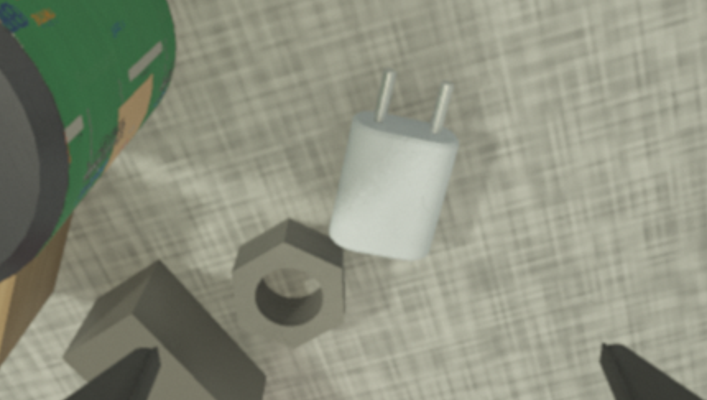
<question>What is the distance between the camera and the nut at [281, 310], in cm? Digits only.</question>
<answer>28.3</answer>
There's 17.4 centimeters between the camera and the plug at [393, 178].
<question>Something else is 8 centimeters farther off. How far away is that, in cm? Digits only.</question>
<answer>25.4</answer>
